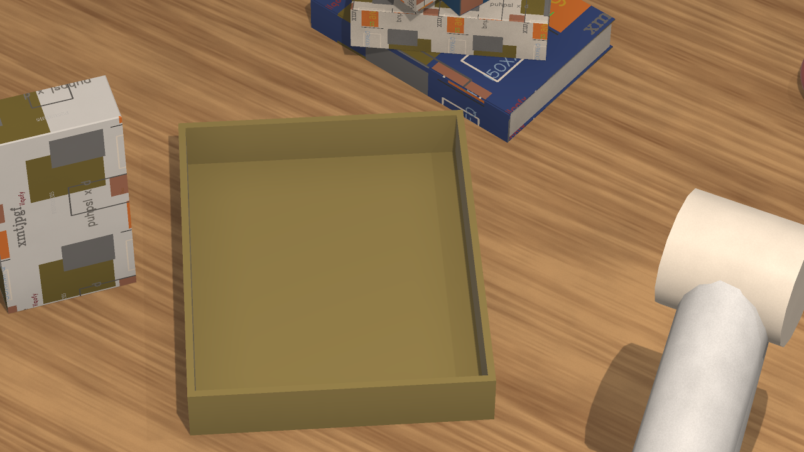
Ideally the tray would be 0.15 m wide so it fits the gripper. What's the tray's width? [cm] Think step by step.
Distance ~ 201.3 cm
Endpoints: (183, 279), (481, 263)
Apparent span = sqrt((481 - 183)**2 + (279 - 263)**2) = 298 px
Focal length ~ 2950 px
Physical span = distance * apparent span / focal length = 201.3 * 298 / 2950 = 20.3 cm
